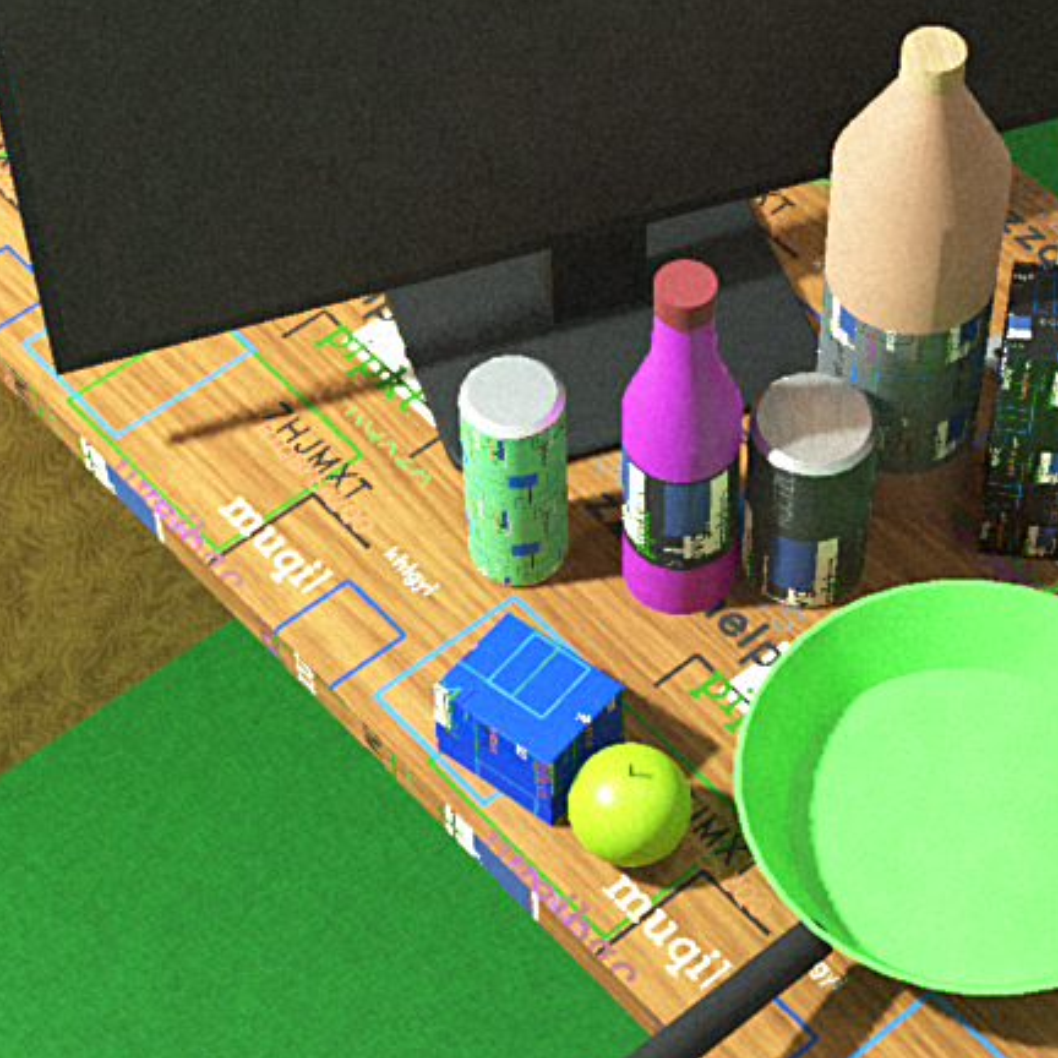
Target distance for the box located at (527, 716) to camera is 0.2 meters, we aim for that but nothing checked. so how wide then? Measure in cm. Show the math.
Depth ~ 156.8 cm
Edge pixels: (454, 666), (588, 757)
Size in pixels = sqrt((588 - 454)**2 + (757 - 666)**2) = 162 px
Focal length ~ 3160 px
Actual size = depth * size in pixels / focal length = 156.8 * 162 / 3160 = 8.0 cm
